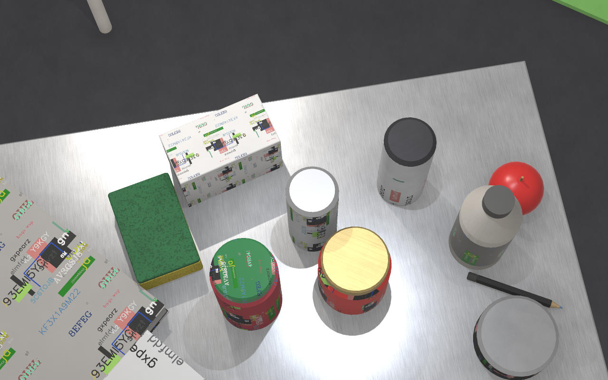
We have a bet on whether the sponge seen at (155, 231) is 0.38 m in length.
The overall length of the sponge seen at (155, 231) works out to 0.11 m.
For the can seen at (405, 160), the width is 0.05 m.
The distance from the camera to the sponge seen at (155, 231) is 1.09 m.
